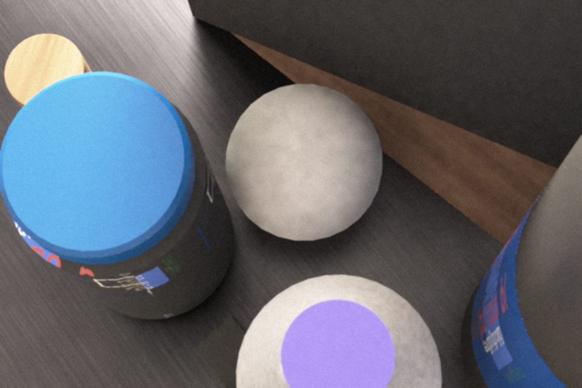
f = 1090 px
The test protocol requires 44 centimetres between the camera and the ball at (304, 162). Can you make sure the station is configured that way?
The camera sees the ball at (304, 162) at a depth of 43 centimetres.
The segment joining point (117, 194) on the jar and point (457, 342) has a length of 18 centimetres.
